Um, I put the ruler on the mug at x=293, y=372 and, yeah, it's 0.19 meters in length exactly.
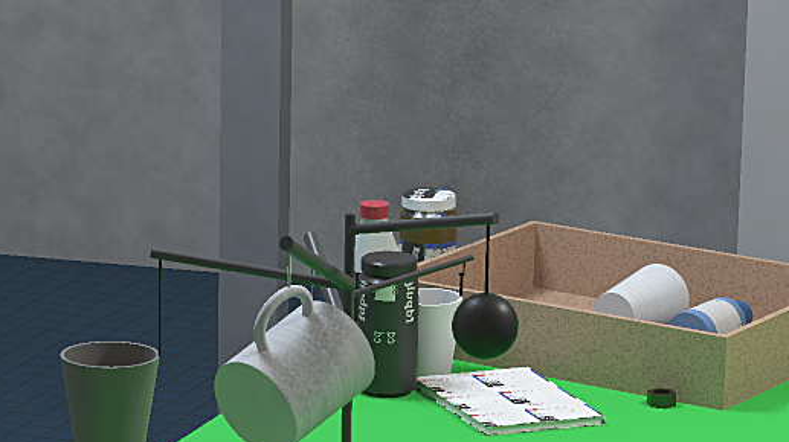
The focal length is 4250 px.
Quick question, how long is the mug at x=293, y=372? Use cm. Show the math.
Real size = 19.0 cm (your figure)
There's nothing to calculate: the length is 19.0 cm.
